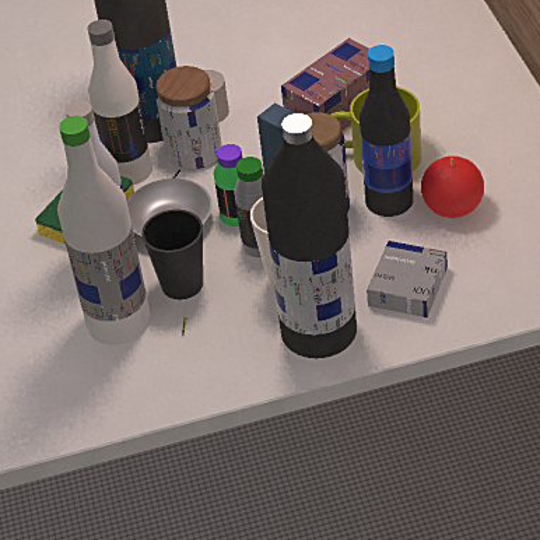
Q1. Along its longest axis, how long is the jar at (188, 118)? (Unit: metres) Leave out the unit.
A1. 0.13

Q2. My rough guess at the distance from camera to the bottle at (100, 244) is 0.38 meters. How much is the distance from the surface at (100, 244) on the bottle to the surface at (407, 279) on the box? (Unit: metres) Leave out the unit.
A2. 0.36

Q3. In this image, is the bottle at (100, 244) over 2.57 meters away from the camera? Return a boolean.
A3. false

